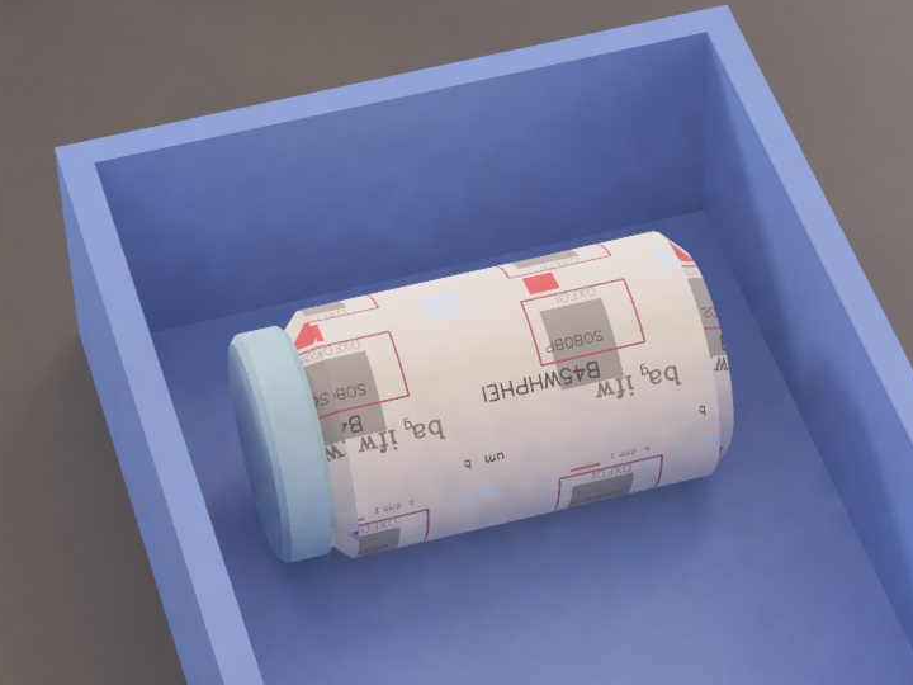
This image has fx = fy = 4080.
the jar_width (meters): 0.069
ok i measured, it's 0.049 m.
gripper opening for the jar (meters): 0.049
